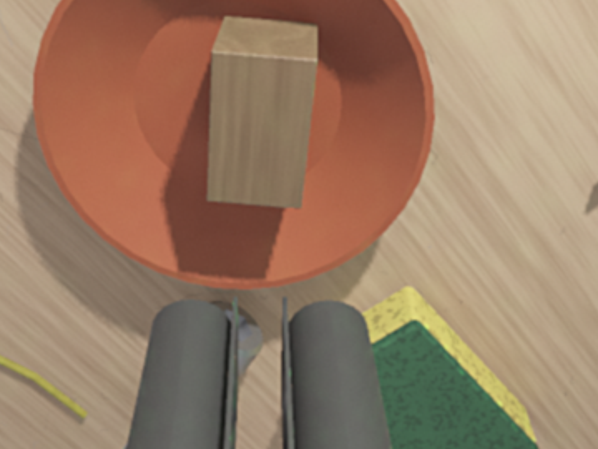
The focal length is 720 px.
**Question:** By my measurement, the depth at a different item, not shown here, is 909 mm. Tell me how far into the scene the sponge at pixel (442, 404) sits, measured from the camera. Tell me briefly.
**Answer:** Looks like 310 mm.

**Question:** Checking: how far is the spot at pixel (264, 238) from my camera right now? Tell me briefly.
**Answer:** It's roughly 286 mm from the lens.

